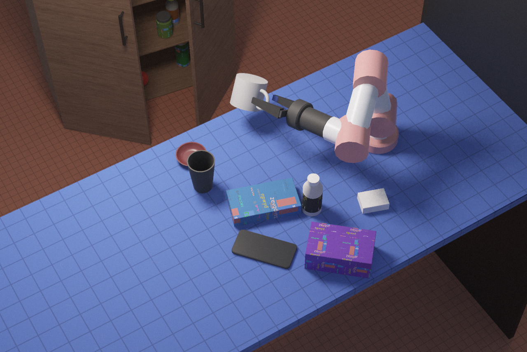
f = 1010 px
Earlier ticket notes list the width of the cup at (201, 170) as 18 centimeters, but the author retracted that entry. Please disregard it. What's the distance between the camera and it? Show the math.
Physical size ≈ 6.1 cm
Edges: (189, 171), (213, 171)
Size in pixels = 213 - 189 = 24 px
Depth = focal length × physical size / size in pixels = 1010 × 6.1 / 24 = 256.7 cm
